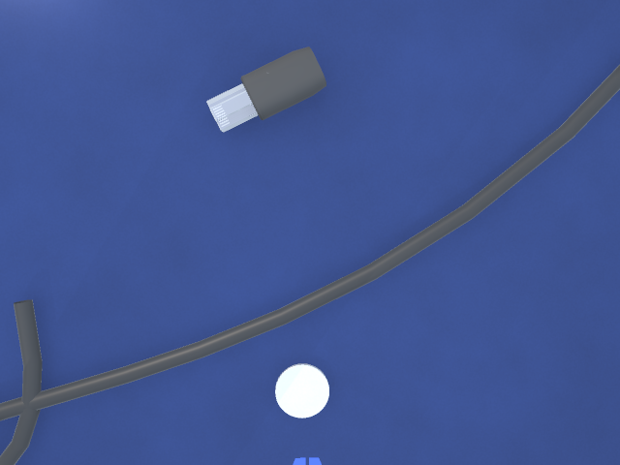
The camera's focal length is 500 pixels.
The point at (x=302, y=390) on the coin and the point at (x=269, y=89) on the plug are 11.6 centimeters apart.
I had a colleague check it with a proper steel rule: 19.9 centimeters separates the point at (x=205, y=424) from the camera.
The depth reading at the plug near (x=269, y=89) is 18 centimeters.
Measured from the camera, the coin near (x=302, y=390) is 19.7 centimeters away.
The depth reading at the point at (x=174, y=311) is 19.6 centimeters.
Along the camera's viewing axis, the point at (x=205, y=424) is 19.9 centimeters out.
